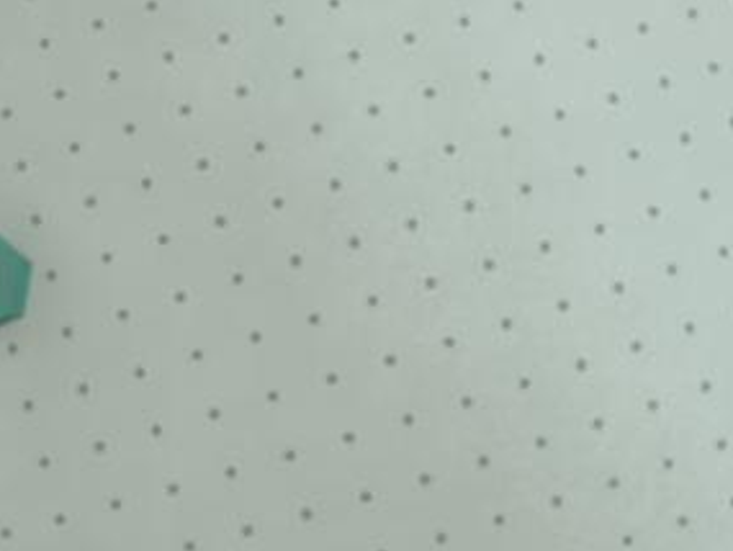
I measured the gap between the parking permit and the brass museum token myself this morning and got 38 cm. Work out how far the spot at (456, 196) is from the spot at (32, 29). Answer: 15.6 cm.
